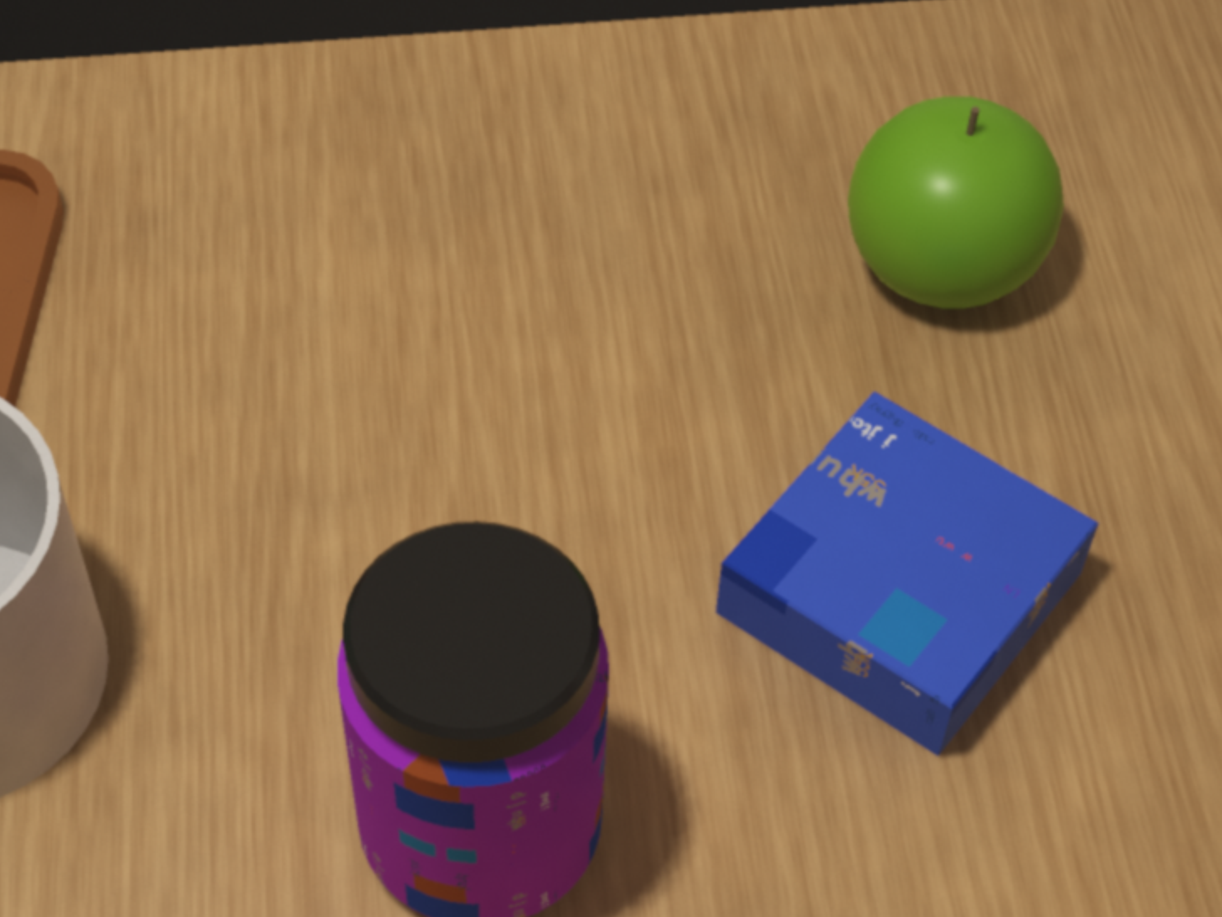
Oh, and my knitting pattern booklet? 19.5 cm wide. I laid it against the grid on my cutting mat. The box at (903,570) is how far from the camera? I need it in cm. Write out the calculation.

True span ≈ 8.0 cm
Endpoints: (788, 491), (1025, 644)
Apparent span = √((1025 − 788)² + (644 − 491)²) = 282 px
Focal length ≈ 2280 px
Depth = focal length × true span / apparent span = 2280 × 8.0 / 282 = 64.7 cm
